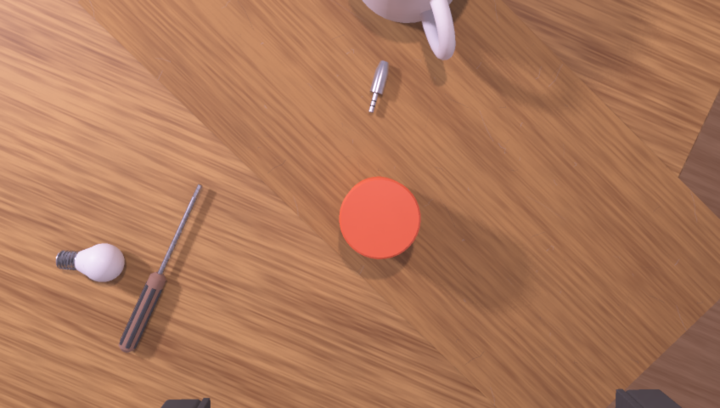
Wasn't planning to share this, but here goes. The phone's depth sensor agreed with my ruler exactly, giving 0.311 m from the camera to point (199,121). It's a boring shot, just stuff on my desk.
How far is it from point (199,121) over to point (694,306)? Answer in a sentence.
It comes to 0.309 m.
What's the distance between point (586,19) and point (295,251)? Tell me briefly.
0.214 m
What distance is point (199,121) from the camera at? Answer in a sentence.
The camera is 0.311 m from point (199,121).
